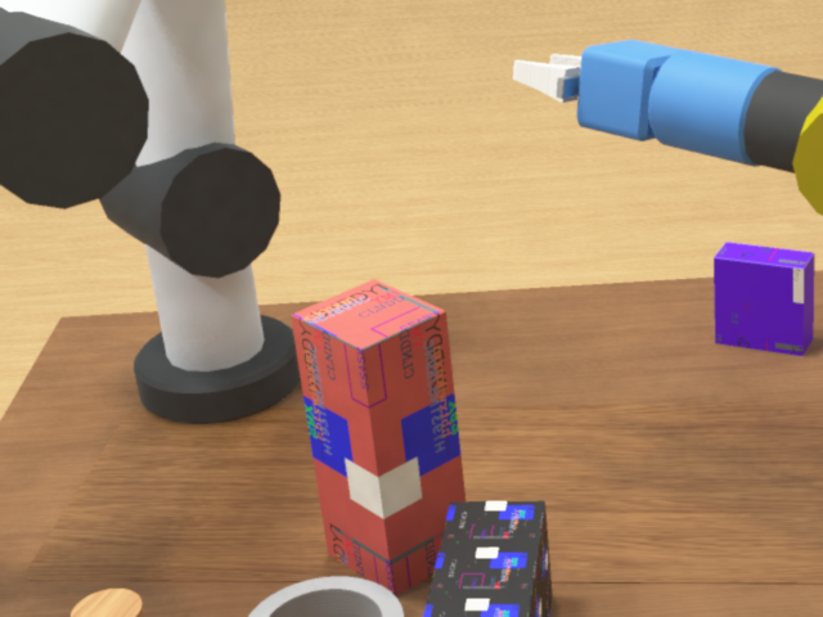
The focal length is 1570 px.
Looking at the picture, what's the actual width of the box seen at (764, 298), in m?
Roughly 0.08 m
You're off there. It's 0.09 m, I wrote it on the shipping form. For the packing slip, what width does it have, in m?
0.09 m
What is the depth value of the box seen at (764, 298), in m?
Roughly 1.42 m
